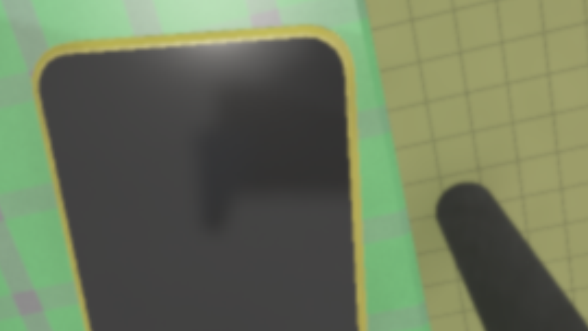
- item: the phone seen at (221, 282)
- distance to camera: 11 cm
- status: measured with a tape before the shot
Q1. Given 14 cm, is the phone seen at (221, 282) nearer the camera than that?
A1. Yes

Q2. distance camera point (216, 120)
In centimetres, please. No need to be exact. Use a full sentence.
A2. The depth of point (216, 120) is 10 cm.

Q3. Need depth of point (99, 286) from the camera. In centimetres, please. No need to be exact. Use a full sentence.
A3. Seen from the camera, point (99, 286) lies at a depth of 11 cm.

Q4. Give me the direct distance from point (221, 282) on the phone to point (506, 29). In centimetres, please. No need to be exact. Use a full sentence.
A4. Going straight from point (221, 282) on the phone to point (506, 29) covers 59 cm.

